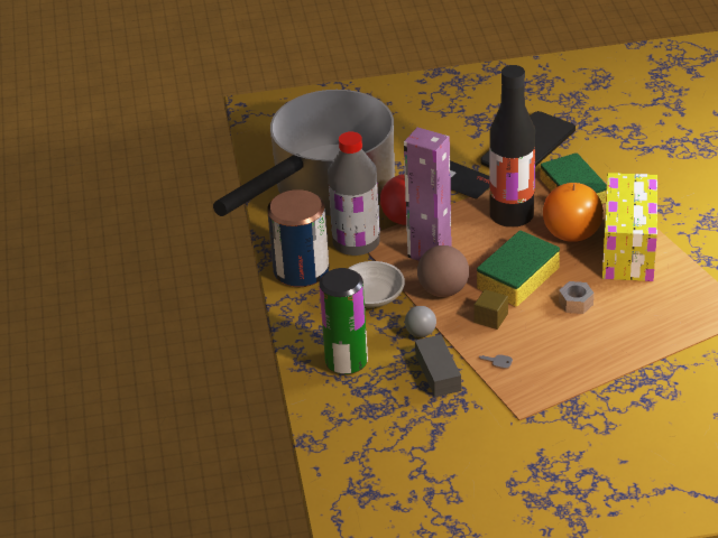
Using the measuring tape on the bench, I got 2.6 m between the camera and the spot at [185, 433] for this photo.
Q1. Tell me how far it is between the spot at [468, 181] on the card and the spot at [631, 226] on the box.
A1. 0.23 m

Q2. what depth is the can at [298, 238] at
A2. 1.74 m

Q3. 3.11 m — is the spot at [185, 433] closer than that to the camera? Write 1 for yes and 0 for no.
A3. 1

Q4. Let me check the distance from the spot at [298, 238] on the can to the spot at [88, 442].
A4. 0.96 m

